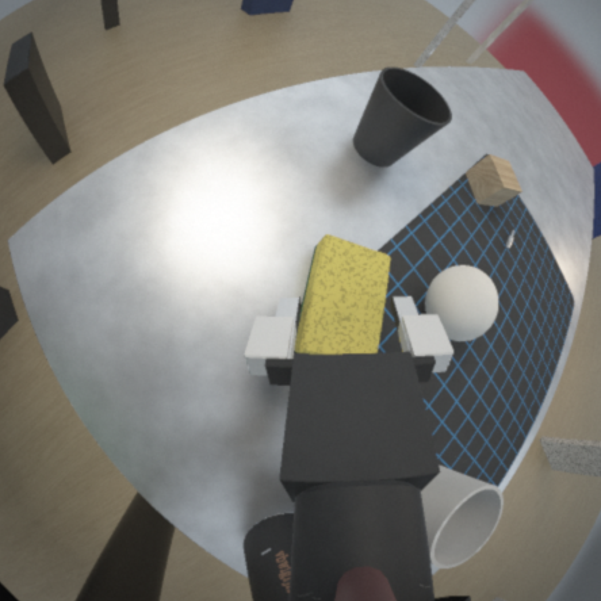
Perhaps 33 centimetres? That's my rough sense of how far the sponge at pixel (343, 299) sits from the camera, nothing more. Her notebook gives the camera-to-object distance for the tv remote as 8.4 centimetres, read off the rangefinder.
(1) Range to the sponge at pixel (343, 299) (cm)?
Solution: 19.5 centimetres.
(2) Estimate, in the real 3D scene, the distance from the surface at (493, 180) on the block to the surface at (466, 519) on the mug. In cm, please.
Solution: 36 centimetres.
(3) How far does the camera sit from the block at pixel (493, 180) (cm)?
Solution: 26 centimetres.
